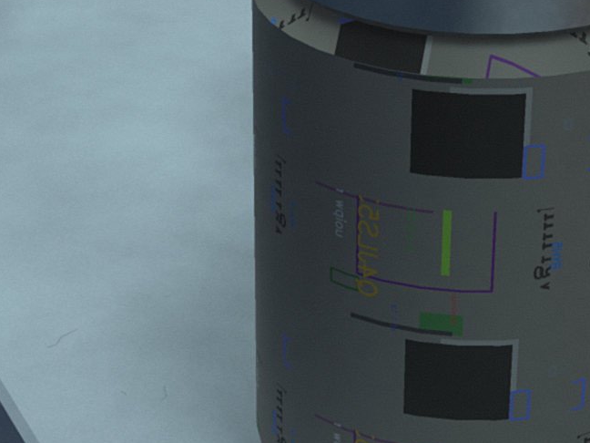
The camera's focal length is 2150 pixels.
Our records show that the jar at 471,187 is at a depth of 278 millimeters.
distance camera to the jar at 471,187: 278 millimeters
